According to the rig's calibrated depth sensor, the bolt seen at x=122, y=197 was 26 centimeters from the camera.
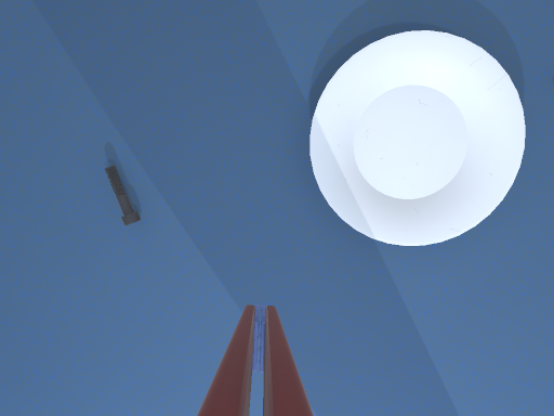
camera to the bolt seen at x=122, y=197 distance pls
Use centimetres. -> 26
